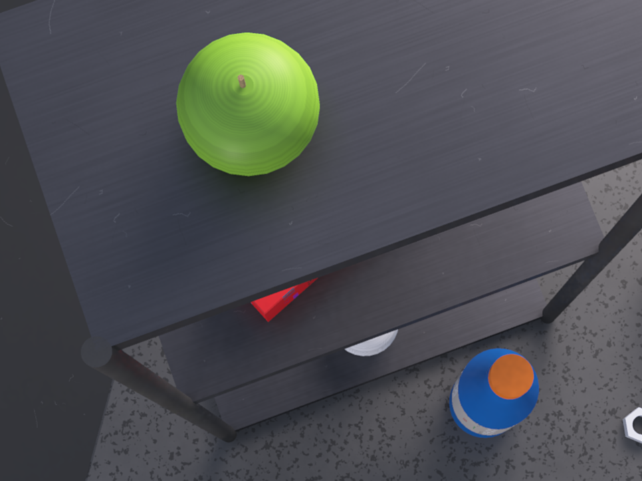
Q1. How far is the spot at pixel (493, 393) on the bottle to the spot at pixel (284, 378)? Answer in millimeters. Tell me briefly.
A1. 249 mm

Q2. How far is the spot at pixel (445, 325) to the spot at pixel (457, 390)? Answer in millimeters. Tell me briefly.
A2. Estimated: 117 mm.

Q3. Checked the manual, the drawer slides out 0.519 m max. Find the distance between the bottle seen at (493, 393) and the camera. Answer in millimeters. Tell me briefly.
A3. It's roughly 1005 mm from the lens.

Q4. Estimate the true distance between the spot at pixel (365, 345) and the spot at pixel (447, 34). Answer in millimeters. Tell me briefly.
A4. It comes to 552 mm.

